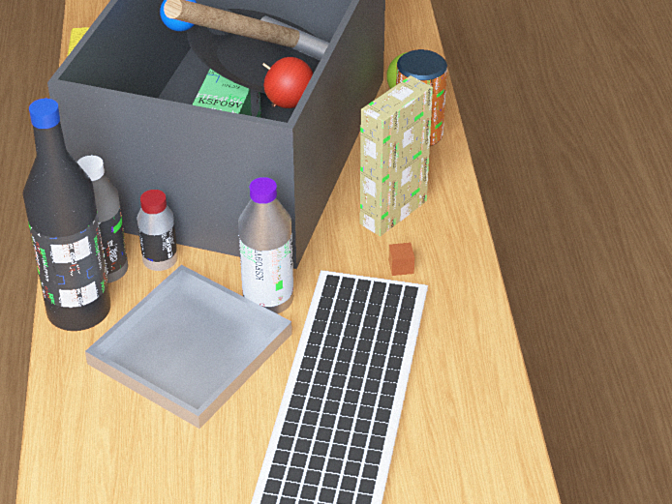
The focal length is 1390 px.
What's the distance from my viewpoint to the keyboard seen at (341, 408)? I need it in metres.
1.51
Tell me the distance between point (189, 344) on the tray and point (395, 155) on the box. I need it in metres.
0.33
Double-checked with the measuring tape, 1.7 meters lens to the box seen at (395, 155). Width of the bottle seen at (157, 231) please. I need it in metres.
0.04
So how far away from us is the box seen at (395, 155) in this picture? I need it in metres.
1.7
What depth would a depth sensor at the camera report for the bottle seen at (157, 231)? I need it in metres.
1.67
